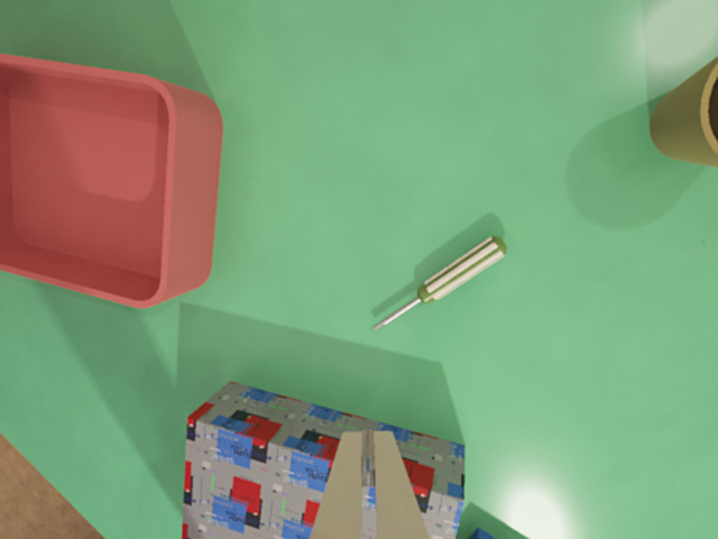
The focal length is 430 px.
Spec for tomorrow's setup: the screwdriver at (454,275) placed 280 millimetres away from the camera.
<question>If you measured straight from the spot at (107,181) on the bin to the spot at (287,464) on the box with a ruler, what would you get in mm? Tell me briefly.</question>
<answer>About 289 millimetres, straight-line.</answer>
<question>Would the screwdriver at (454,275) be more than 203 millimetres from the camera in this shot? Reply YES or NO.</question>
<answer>YES</answer>
